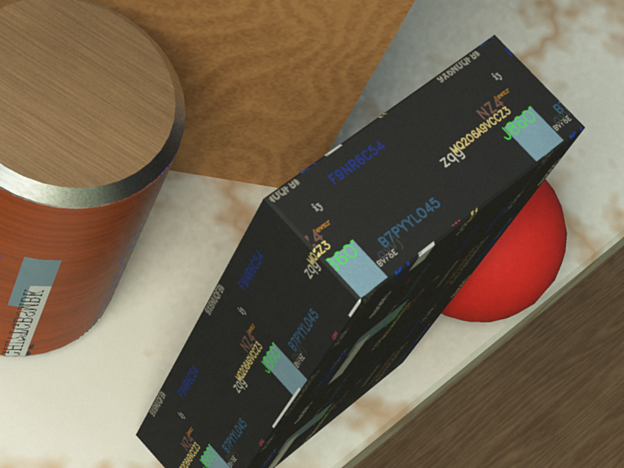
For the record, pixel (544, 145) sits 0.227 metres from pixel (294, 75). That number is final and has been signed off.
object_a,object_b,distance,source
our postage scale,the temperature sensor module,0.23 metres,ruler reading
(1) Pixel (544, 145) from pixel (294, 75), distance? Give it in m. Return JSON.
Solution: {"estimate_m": 0.227}
